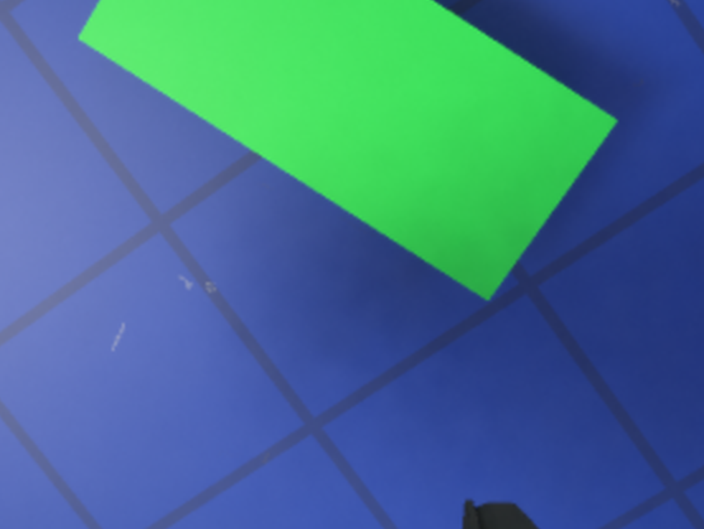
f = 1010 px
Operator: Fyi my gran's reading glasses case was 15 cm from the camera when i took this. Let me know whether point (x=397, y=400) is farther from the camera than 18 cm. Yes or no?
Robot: yes
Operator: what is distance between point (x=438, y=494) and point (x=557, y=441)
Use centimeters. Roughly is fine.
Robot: 3
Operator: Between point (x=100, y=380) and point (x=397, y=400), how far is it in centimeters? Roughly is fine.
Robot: 6
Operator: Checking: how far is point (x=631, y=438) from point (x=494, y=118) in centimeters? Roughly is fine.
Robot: 8
